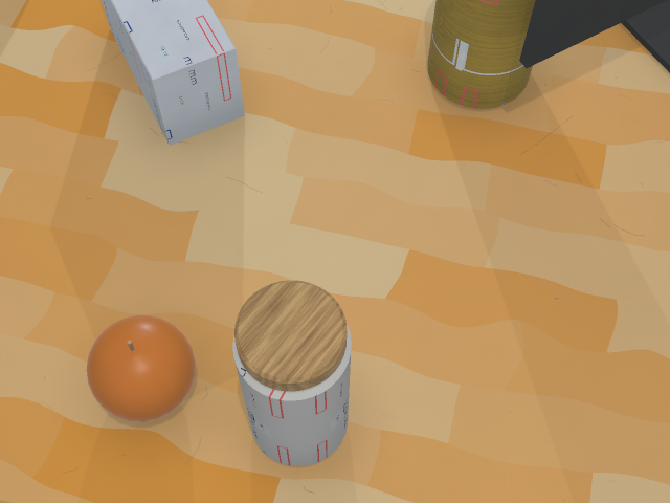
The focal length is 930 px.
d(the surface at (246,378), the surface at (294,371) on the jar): 32 millimetres
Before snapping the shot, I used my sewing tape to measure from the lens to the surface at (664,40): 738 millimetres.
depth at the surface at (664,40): 738 millimetres
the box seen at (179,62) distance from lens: 639 millimetres
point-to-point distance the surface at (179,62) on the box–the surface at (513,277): 275 millimetres
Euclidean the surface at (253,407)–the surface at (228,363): 113 millimetres
